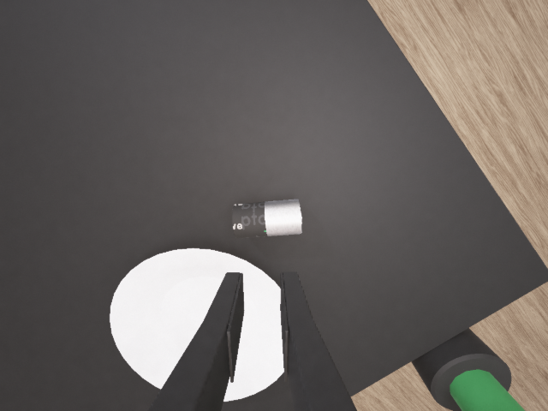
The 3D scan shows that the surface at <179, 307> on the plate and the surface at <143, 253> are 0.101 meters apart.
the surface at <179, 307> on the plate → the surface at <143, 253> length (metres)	0.101
